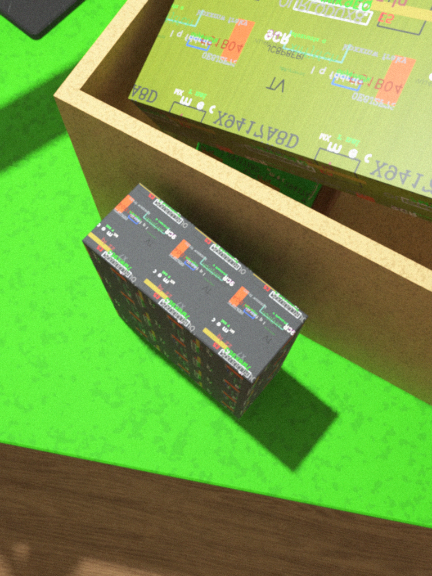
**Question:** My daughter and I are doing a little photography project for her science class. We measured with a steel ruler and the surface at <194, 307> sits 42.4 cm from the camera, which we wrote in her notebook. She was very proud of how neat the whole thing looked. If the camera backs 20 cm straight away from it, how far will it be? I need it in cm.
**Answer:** Going by the figure you gave, it's 62.4 cm.

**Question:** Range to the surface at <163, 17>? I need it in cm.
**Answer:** 50.5 cm from the camera.

